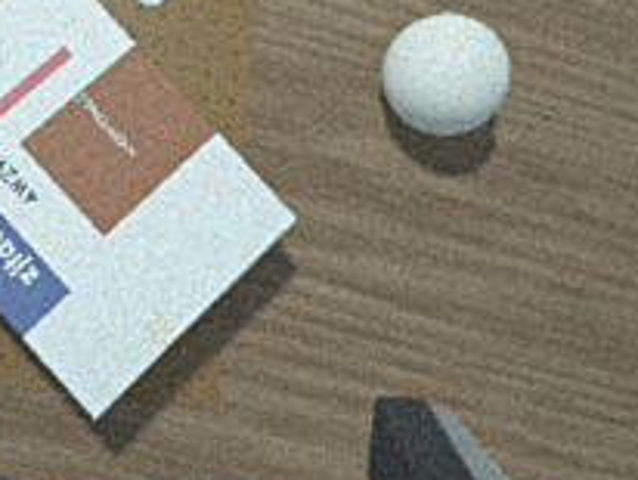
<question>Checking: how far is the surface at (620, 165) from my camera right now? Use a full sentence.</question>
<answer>Seen from the camera, the surface at (620, 165) lies at a depth of 513 millimetres.</answer>
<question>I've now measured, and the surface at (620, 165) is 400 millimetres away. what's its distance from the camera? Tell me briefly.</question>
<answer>The camera depth at the surface at (620, 165) is 400 millimetres.</answer>
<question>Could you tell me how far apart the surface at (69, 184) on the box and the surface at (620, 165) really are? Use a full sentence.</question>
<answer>The segment joining the surface at (69, 184) on the box and the surface at (620, 165) has a length of 267 millimetres.</answer>
